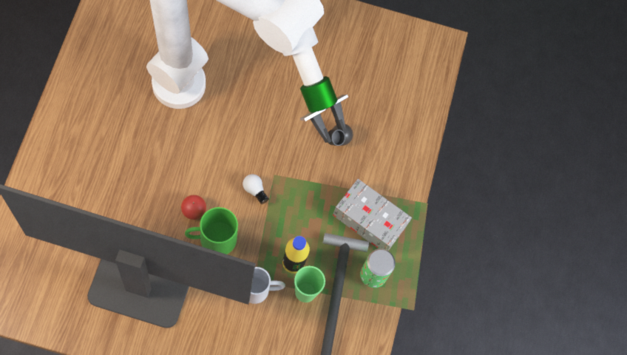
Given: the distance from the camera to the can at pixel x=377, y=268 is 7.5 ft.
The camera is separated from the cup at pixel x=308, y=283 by 7.8 ft.
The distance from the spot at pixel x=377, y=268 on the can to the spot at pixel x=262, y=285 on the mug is 0.9 ft.
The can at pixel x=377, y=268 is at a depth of 7.5 ft.
